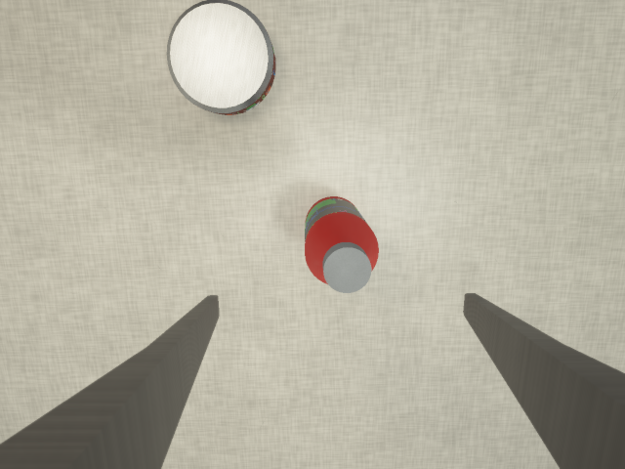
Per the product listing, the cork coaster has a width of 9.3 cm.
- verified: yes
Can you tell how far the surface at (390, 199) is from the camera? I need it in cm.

Measured from the camera, the surface at (390, 199) is 38.1 cm away.

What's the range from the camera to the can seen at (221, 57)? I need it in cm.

The camera is separated from the can seen at (221, 57) by 31.8 cm.

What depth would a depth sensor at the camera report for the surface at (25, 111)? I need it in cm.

The surface at (25, 111) is at a depth of 35.9 cm.

